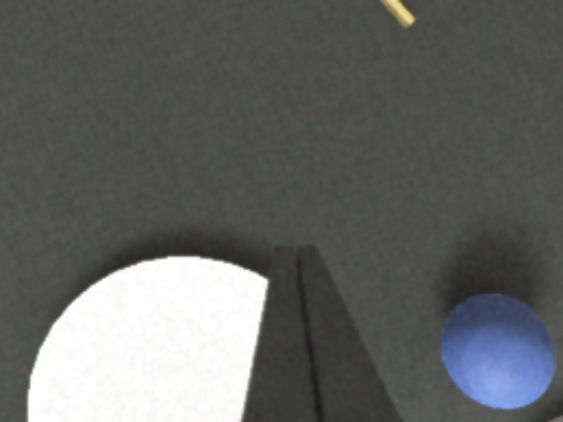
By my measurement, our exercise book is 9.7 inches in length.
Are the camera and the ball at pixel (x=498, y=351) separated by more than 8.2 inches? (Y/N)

Y

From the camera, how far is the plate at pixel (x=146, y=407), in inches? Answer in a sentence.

Relative to the camera, the plate at pixel (x=146, y=407) sits at a depth of 14.6 inches.

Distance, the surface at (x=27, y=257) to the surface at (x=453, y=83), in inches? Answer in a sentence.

Measured point to point, the surface at (x=27, y=257) and the surface at (x=453, y=83) are 10.9 inches apart.

